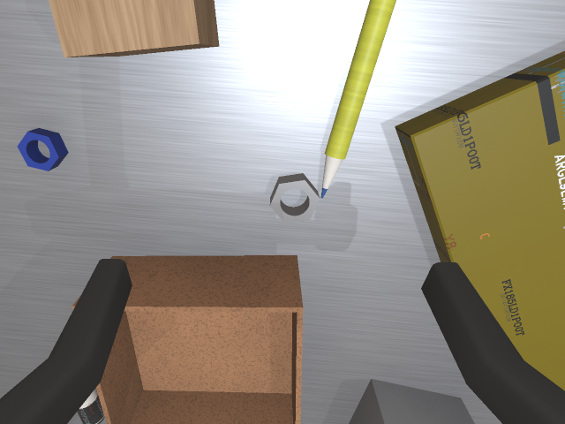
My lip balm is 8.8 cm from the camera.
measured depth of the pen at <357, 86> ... 14.2 cm
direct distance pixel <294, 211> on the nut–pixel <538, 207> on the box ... 9.6 cm
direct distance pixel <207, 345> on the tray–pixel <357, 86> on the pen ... 15.5 cm
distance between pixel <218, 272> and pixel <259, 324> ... 4.7 cm
